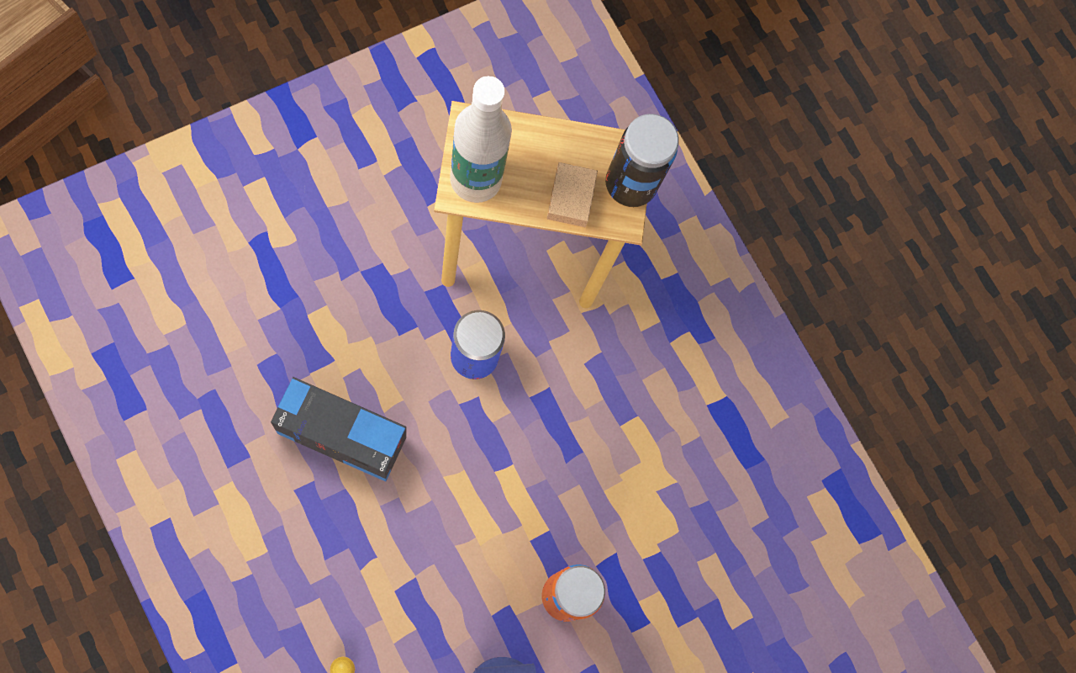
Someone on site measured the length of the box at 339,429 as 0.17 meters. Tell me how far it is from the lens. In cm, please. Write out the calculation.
True span = 17.0 cm (given)
Edge pixels: (279, 402), (397, 454)
Span in pixels = √((397 − 279)² + (454 − 402)²) = 129 px
Focal length ≈ 1240 px
Depth = focal length × true span ÷ span in pixels = 1240 × 17.0 ÷ 129 = 163.4 cm
